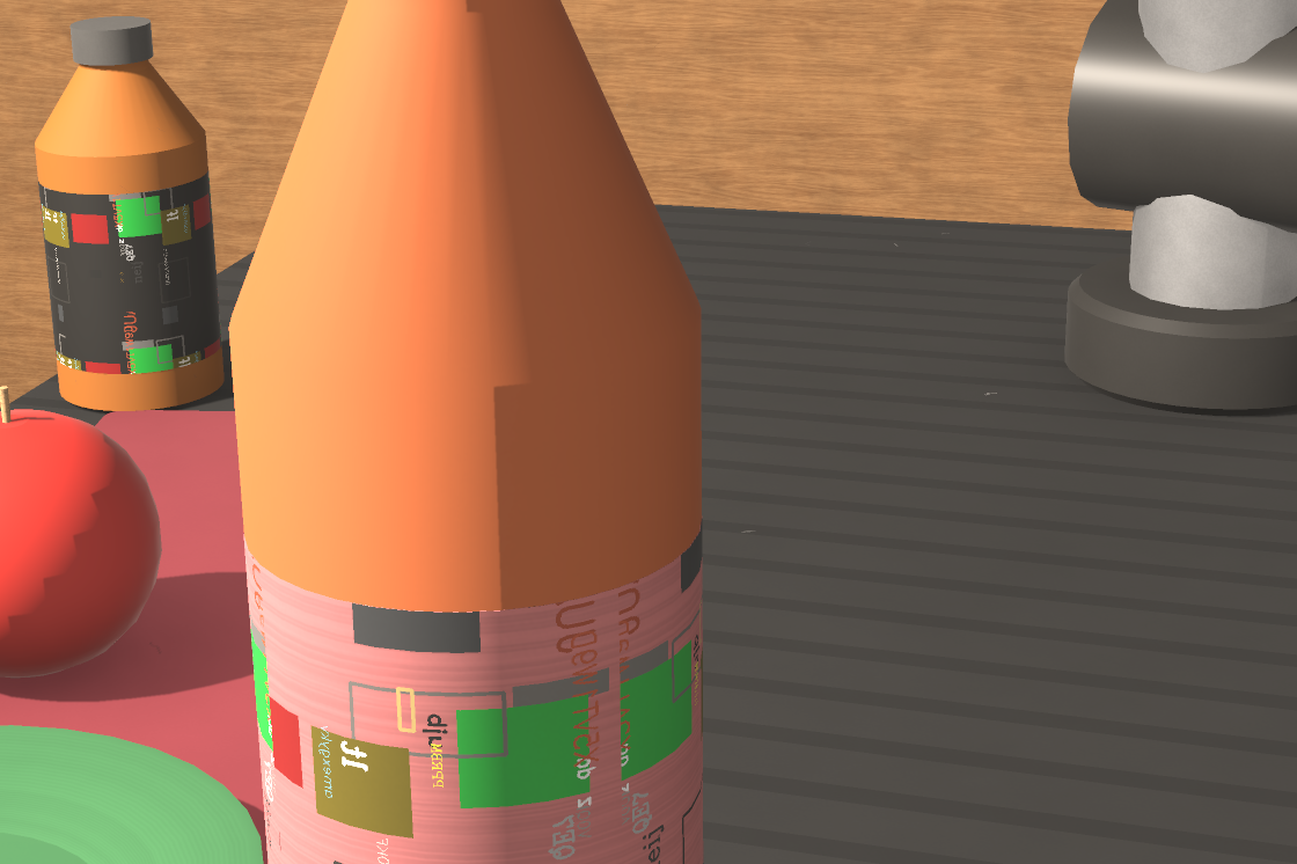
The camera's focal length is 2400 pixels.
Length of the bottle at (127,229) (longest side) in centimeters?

~14.8 centimeters

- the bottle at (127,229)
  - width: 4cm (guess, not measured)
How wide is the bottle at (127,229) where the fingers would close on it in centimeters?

~6.4 centimeters

